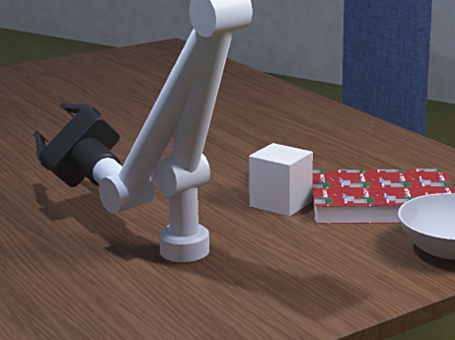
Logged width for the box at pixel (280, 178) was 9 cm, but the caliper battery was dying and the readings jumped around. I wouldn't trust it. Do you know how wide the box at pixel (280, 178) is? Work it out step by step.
Depth: about 164.8 cm
Edge pixels: (250, 179), (312, 179)
Apparent size = 312 - 250 = 62 px
Focal length: about 1070 px
Actual size = depth * apparent size / focal length = 164.8 * 62 / 1070 = 9.5 cm
